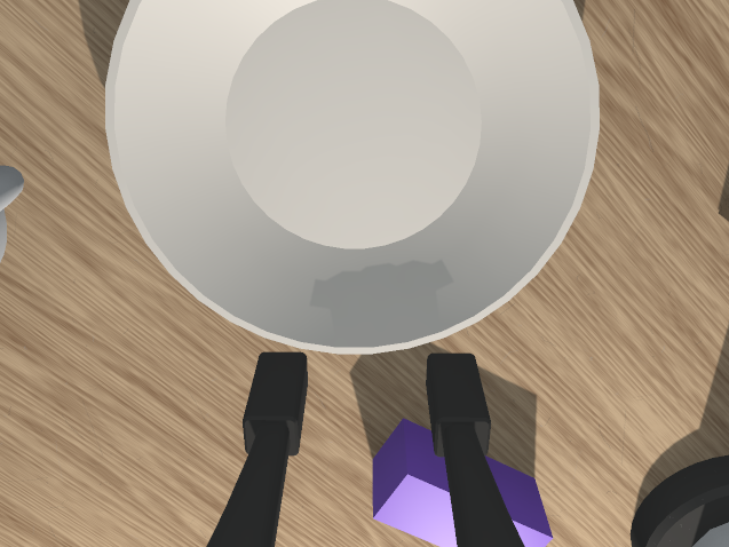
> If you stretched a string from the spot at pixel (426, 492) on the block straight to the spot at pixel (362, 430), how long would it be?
0.045 meters
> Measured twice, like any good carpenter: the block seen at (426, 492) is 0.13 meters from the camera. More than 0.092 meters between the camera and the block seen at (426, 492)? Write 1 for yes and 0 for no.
1
